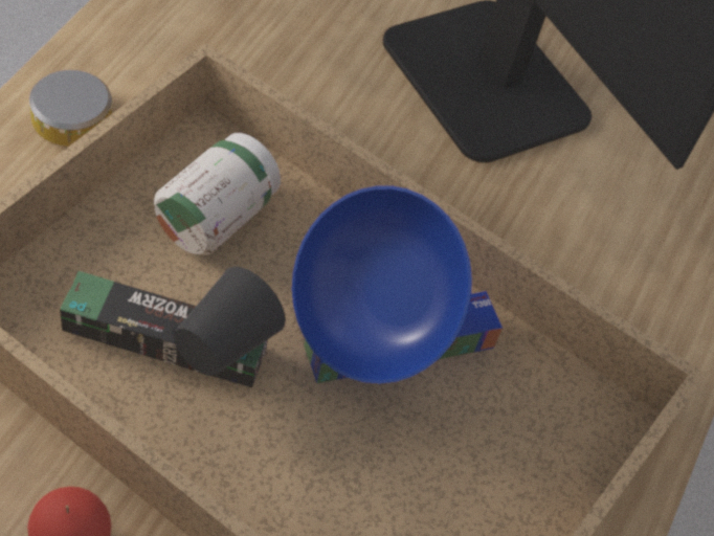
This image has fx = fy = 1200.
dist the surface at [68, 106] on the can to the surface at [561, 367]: 57 cm.
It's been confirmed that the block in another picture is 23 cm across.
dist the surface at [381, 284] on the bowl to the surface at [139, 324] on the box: 22 cm.
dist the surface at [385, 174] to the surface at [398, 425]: 25 cm.
